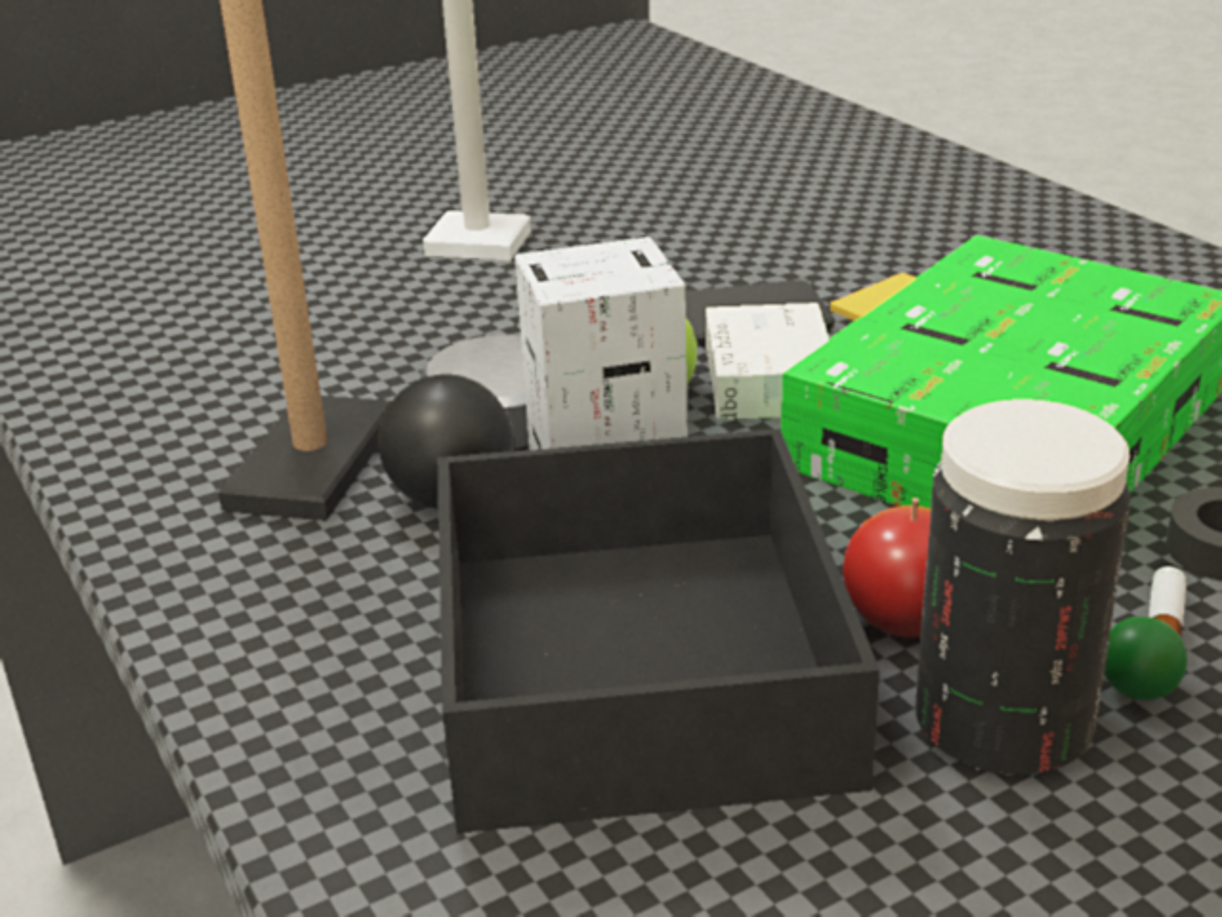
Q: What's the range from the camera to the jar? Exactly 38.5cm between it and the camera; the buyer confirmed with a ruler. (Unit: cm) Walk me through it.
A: Distance from the camera ~ 38.5 cm (from the question)
No estimate is needed, so the answer is 38.5 cm.
